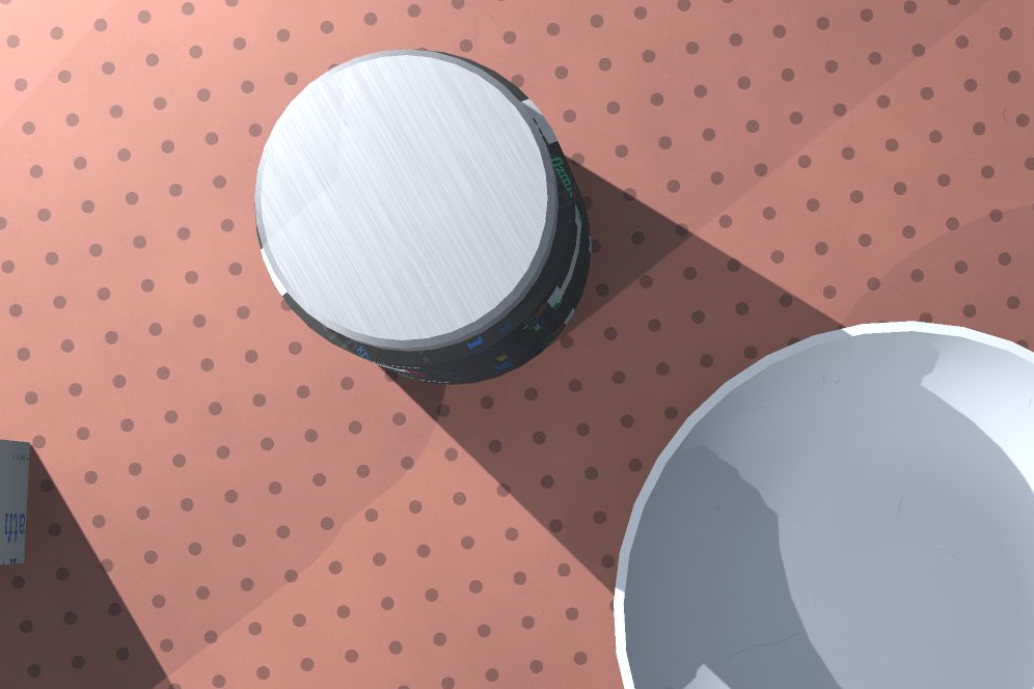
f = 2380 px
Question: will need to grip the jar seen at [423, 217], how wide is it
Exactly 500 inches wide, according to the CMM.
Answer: About 3.3 inches, going by the photo. Is 500 inches a typo?

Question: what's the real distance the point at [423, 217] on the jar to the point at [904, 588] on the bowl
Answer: approximately 8.1 inches

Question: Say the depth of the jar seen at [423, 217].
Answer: approximately 24.7 inches

